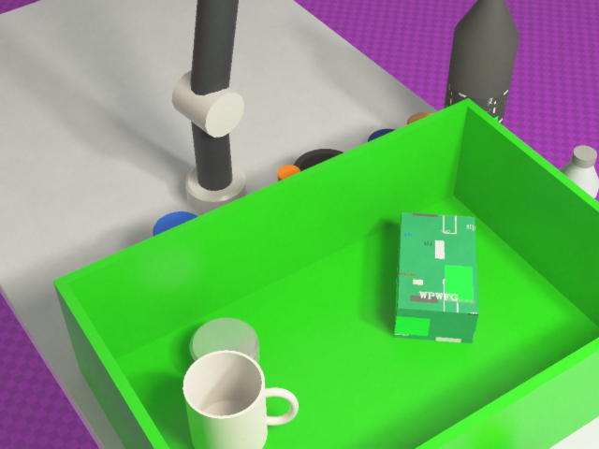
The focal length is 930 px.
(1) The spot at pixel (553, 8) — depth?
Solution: The spot at pixel (553, 8) has a depth from the camera of 2865 millimeters.
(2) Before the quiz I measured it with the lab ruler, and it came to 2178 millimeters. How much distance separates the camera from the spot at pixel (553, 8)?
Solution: The range from the camera to the spot at pixel (553, 8) is 2178 millimeters.
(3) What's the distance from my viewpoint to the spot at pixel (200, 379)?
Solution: Along the camera's viewing axis, the spot at pixel (200, 379) is 805 millimeters out.
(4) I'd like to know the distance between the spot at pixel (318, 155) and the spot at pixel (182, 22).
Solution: Taking depth into account, the spot at pixel (318, 155) and the spot at pixel (182, 22) are 369 millimeters apart.
